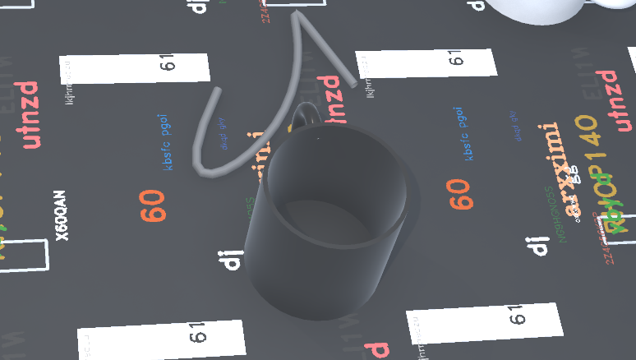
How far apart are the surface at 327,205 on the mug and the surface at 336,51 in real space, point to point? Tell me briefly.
About 0.14 meters, straight-line.

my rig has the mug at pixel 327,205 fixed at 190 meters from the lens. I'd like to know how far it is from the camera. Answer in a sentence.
I think there's been a mix-up: it looks like 1 meter, not 190 meters.

